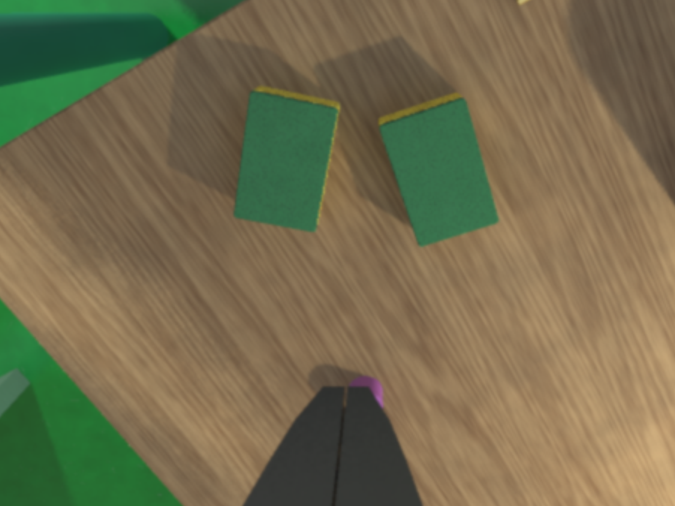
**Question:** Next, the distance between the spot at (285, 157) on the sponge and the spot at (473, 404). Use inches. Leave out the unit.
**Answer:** 11.2

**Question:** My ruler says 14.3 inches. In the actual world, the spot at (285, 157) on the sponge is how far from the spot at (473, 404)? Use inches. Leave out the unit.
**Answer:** 14.3

